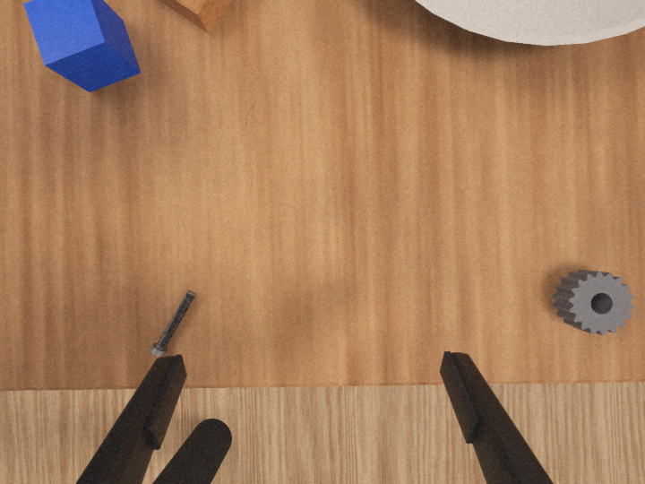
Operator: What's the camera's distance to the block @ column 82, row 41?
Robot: Approx. 12.9 cm
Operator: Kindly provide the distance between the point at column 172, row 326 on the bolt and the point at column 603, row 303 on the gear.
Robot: Approx. 16.6 cm
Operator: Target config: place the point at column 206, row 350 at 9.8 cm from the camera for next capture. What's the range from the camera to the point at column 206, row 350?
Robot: Approx. 15 cm
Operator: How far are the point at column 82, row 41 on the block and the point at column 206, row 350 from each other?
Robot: Approx. 12.3 cm
